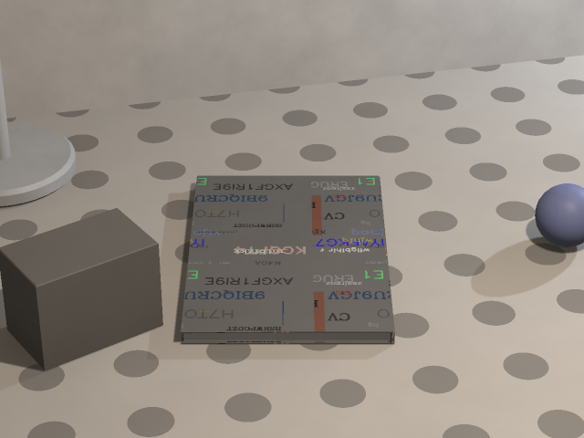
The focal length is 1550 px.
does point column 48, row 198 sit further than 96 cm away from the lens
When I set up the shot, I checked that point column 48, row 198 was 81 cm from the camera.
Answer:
no
